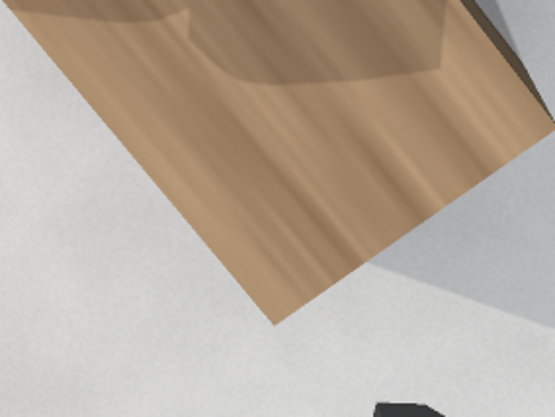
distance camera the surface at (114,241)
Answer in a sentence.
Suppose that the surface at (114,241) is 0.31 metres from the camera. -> The surface at (114,241) has a depth from the camera of 0.31 metres.
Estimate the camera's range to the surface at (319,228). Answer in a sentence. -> The range from the camera to the surface at (319,228) is 0.253 metres.
